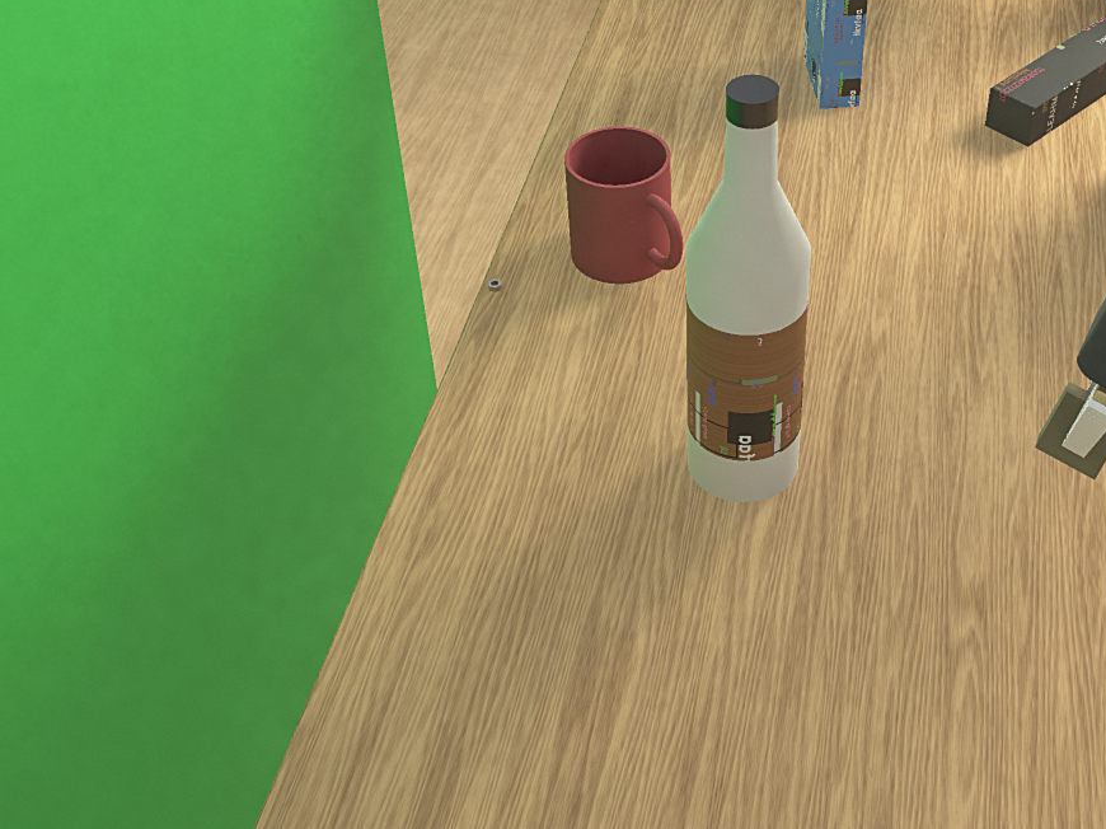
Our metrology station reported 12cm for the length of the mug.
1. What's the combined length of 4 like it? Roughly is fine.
48cm
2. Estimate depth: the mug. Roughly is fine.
111cm
